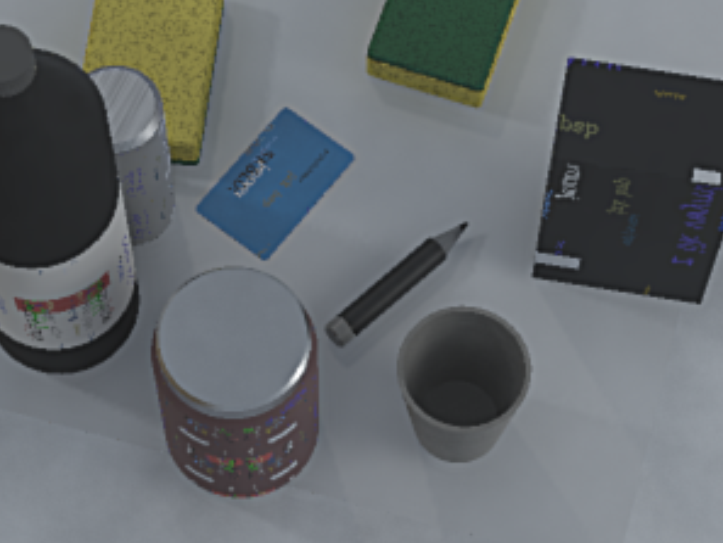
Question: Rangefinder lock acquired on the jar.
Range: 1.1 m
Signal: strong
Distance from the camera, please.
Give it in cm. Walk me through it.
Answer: Depth: about 110.0 cm (from the question)
Answer: 110.0 cm
